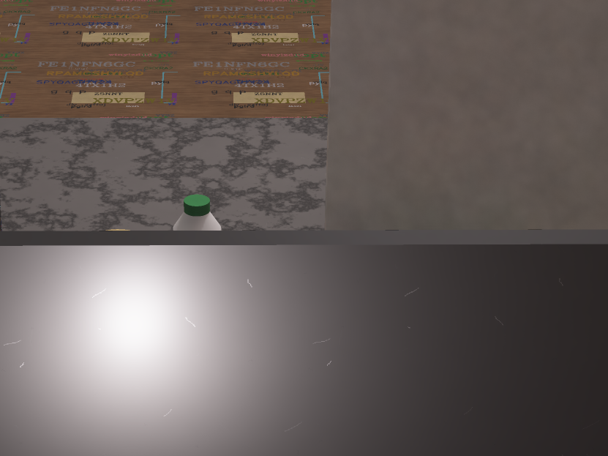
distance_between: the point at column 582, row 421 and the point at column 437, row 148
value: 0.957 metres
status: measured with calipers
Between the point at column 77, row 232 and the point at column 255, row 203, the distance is 1.472 metres.
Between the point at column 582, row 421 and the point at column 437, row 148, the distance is 0.957 metres.
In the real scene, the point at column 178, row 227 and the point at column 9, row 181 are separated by 0.487 metres, point to point.
